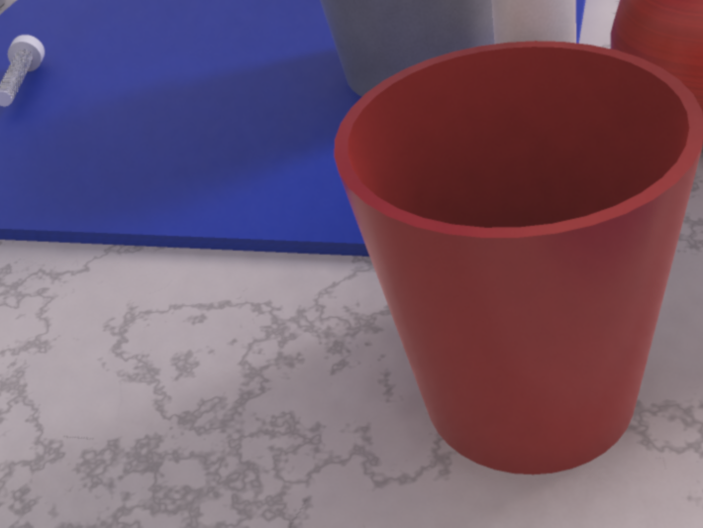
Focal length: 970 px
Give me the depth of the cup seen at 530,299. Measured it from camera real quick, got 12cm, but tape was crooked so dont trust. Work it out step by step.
Real size ≈ 6.8 cm
Edge pixels: (352, 207), (664, 288)
Apparent size = √((664 − 352)² + (288 − 207)²) = 322 px
Distance = focal length × real size / apparent size = 970 × 6.8 / 322 = 20.5 cm
